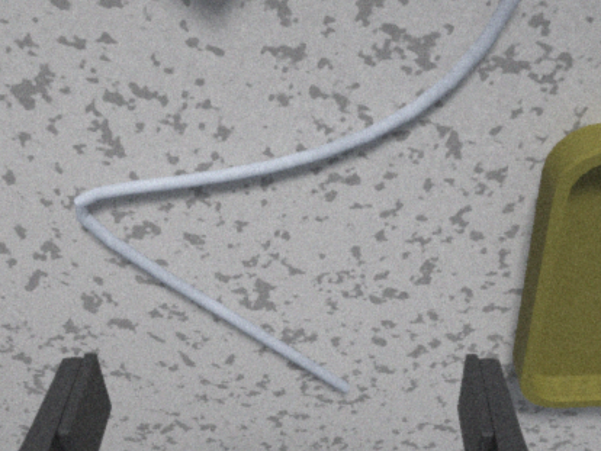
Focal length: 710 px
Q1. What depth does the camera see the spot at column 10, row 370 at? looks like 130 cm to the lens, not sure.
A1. 41.1 cm.

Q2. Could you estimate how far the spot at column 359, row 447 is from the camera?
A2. 45.8 cm.

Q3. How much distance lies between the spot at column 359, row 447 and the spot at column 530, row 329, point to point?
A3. 15.7 cm.

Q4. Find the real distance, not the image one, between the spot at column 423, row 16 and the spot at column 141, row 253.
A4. 17.5 cm.

